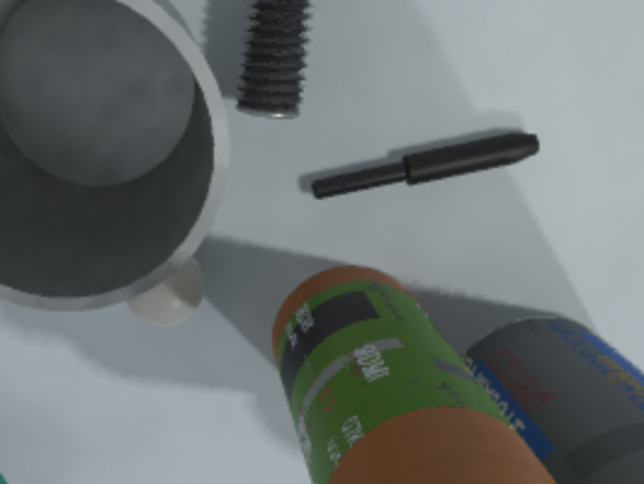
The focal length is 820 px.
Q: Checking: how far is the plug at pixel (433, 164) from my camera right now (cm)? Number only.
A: 26.5
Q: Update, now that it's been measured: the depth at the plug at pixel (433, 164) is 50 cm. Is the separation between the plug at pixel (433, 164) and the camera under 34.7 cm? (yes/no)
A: No
